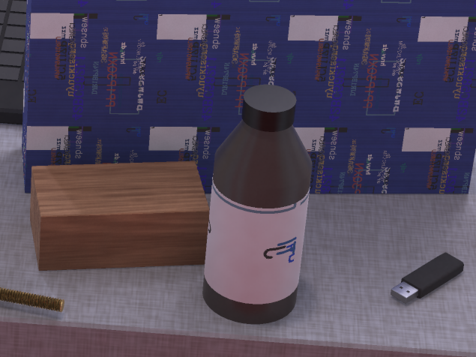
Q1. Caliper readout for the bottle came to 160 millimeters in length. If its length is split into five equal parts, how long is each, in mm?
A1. 32 millimeters

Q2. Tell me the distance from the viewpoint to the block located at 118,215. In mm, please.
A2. 1366 millimeters

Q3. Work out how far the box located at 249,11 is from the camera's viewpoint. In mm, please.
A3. 1393 millimeters

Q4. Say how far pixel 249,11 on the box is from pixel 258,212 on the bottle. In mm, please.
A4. 160 millimeters

